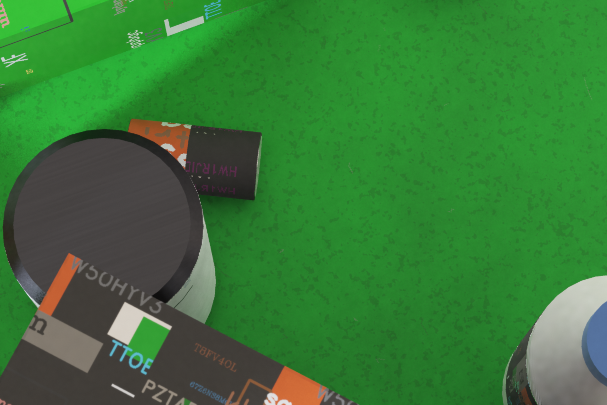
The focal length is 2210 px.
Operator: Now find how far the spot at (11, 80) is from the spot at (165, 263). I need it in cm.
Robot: approx. 15.2 centimetres
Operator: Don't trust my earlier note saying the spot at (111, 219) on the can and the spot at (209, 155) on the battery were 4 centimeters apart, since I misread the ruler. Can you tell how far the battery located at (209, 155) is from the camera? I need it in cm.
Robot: approx. 82.5 centimetres
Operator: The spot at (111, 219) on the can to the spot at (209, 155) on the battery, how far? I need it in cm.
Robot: approx. 10.9 centimetres
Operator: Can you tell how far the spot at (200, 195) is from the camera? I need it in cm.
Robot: approx. 84.8 centimetres
